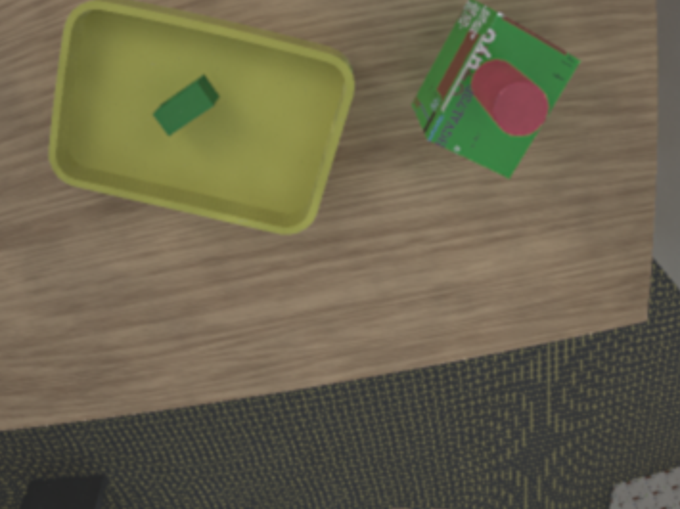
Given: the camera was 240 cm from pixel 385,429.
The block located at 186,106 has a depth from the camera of 59.5 cm.
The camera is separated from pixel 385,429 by 240 cm.
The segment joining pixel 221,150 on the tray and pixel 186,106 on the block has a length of 7.6 cm.
